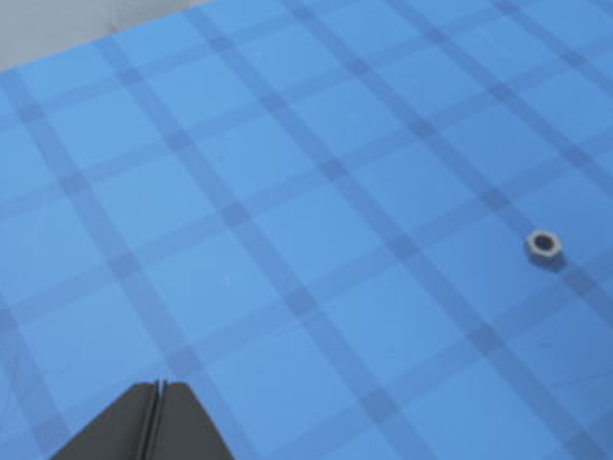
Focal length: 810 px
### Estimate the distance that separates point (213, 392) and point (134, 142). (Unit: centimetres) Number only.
9.9

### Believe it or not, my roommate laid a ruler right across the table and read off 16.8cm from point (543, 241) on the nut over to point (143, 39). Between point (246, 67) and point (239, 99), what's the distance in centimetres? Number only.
1.8

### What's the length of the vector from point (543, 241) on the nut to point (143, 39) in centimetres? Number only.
16.8

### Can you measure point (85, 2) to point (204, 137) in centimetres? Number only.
151.9

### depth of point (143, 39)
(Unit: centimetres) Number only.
31.3

